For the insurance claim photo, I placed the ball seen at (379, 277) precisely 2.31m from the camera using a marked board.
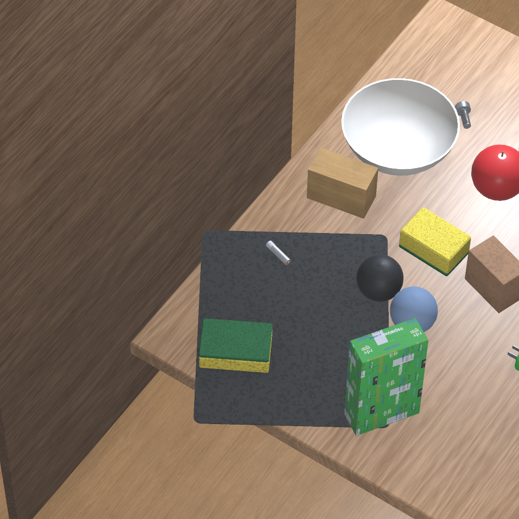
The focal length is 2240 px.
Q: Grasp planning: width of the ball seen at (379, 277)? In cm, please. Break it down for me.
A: Depth = 231.0 cm (from the question)
Opposite edges: (363, 294), (396, 261)
Apparent size = √((396 - 363)² + (294 - 261)²) = 47 px
Real size = depth · apparent size / focal length = 231.0 · 47 / 2240 = 4.8 cm
